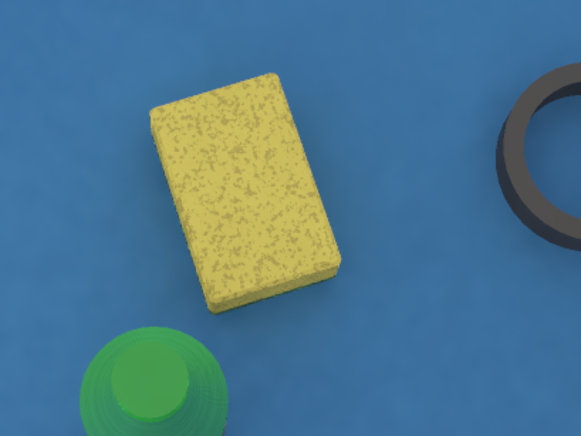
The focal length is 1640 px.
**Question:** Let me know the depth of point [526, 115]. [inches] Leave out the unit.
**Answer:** 33.8

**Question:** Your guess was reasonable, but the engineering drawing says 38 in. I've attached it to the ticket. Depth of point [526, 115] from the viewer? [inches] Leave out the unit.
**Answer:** 38

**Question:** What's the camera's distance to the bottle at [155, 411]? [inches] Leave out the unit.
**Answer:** 28.2

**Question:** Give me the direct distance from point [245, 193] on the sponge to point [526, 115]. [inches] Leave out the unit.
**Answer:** 6.8

